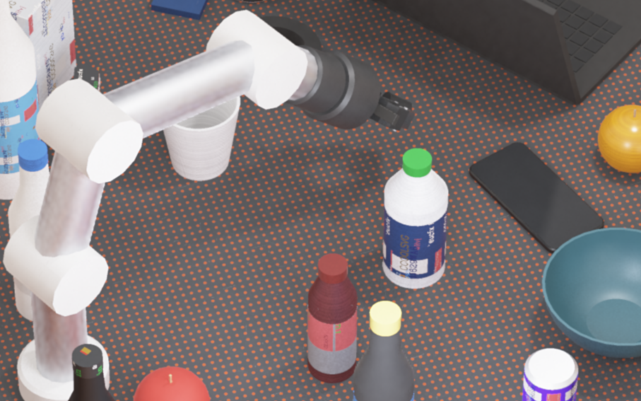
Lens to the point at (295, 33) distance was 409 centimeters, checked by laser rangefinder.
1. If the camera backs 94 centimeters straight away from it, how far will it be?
That would be 503 centimeters.
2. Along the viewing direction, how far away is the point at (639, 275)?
385 centimeters from the camera.
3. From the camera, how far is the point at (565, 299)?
382 centimeters from the camera.
